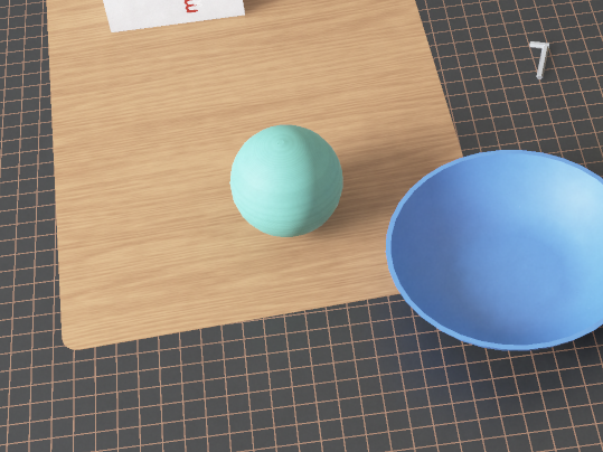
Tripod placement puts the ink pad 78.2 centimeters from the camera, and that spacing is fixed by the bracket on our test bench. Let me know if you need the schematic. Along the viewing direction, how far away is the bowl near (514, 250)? 83.7 centimeters
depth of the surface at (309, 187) 81.7 centimeters
